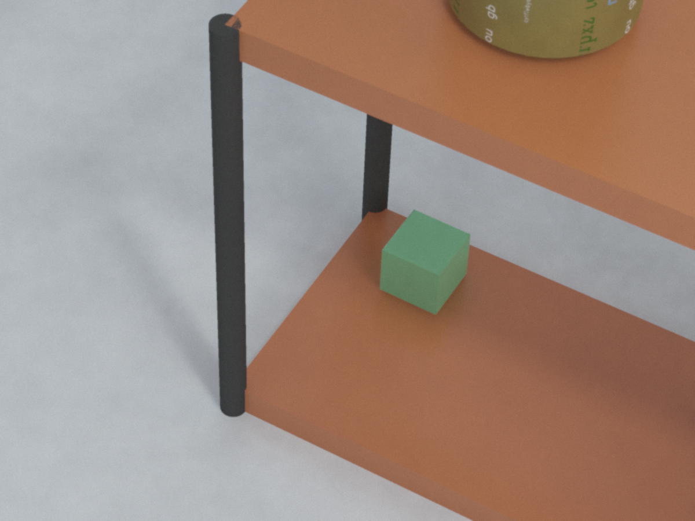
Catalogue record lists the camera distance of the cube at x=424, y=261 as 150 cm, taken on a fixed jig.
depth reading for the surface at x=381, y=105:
120 cm
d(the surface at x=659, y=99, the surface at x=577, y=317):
37 cm
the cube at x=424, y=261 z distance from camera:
150 cm
